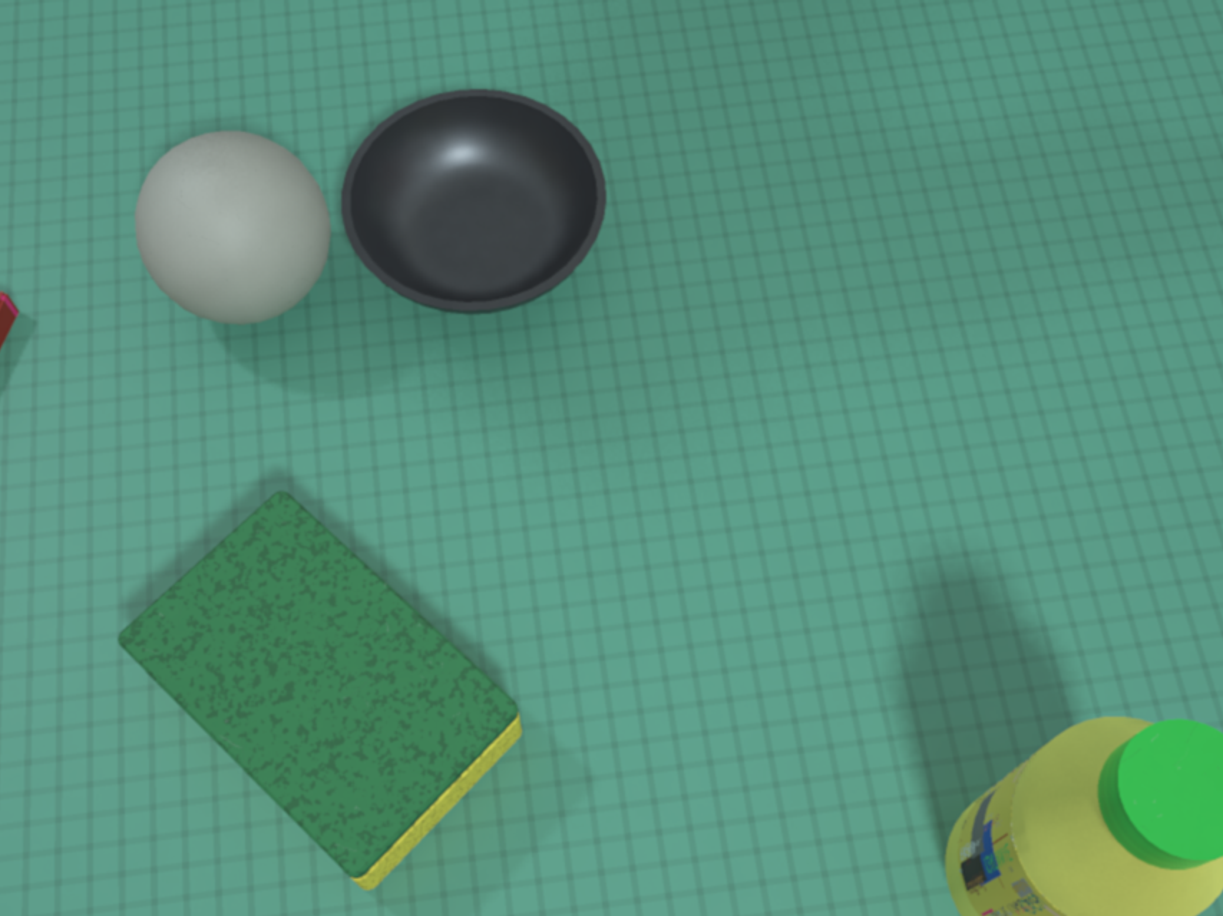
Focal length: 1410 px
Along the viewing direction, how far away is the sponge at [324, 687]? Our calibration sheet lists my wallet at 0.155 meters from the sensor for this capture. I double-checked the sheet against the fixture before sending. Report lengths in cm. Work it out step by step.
Real size: about 6.4 cm
Edge pixels: (241, 766), (405, 602)
Apparent size = sqrt((405 - 241)^2 + (766 - 602)^2) = 232 px
Distance from the camera = focal length * real size / apparent size = 1410 * 6.4 / 232 = 38.9 cm
